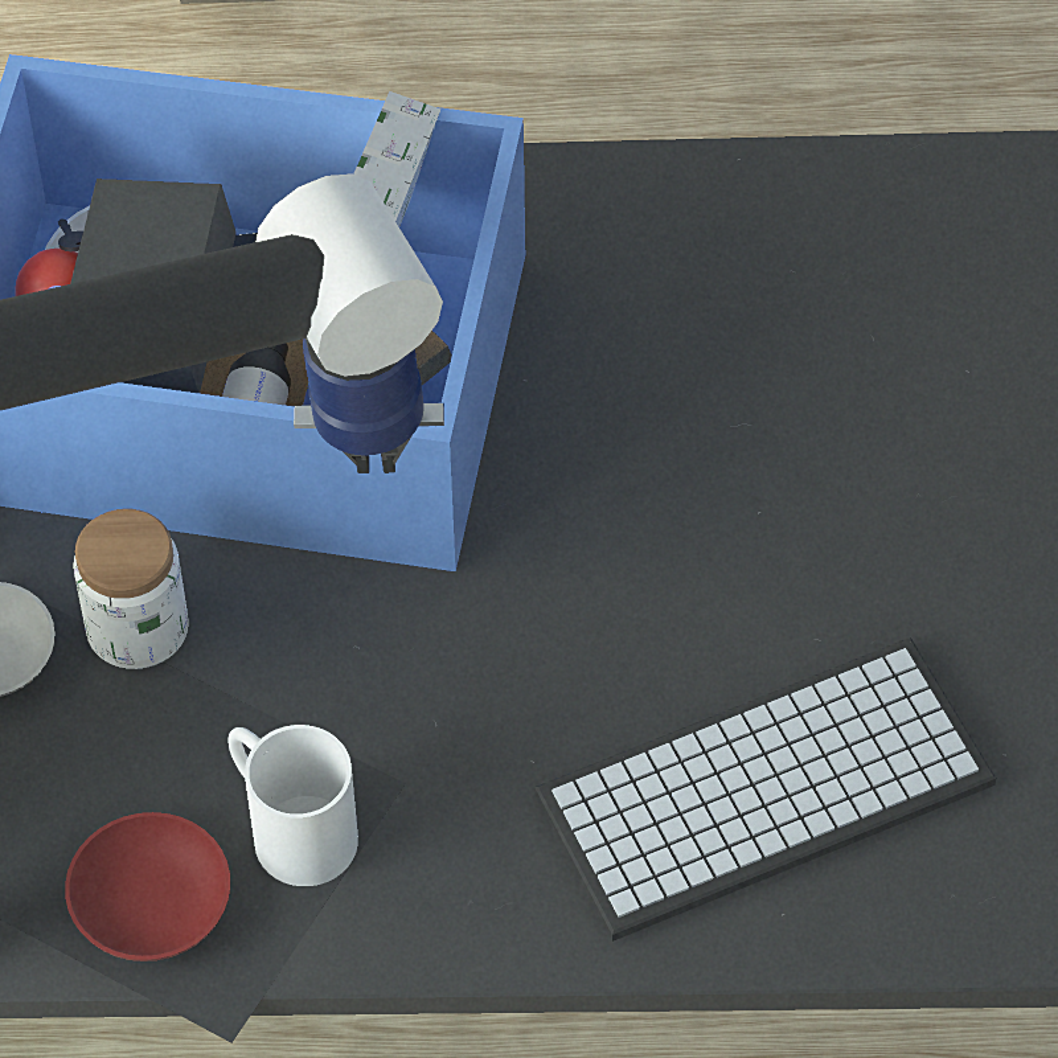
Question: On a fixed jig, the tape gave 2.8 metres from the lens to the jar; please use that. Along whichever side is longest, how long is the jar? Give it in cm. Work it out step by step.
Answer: Depth = 280.0 cm (as stated)
Edge pixels: (117, 509), (143, 667)
Size in the image = sqrt((143 - 117)**2 + (667 - 509)**2) = 160 px
Focal length ~ 3820 px
True size = depth * size in the image / focal length = 280.0 * 160 / 3820 = 11.7 cm
